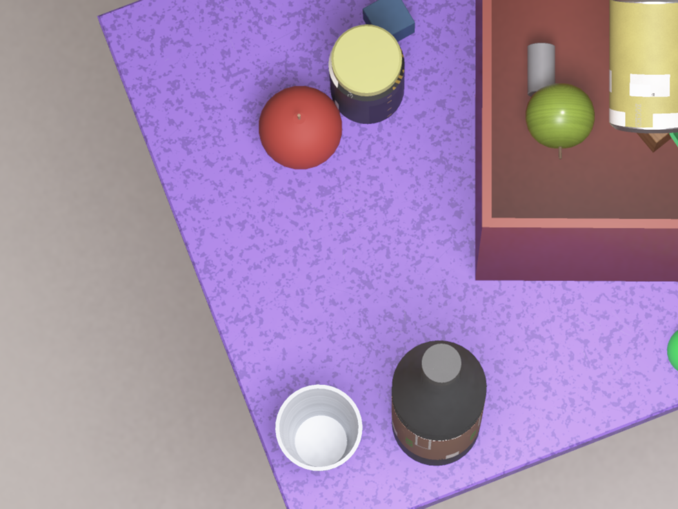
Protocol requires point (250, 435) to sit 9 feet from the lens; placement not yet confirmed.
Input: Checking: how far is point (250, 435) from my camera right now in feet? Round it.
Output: Roughly 11 feet.
